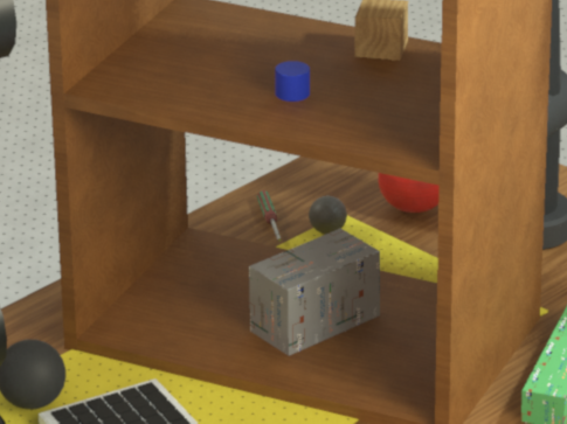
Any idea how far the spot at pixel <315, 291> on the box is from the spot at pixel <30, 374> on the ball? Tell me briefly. That's roughly 0.3m.
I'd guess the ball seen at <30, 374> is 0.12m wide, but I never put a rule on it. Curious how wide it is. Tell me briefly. 0.06m or so.
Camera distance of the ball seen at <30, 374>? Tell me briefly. Depth: 2.77m.
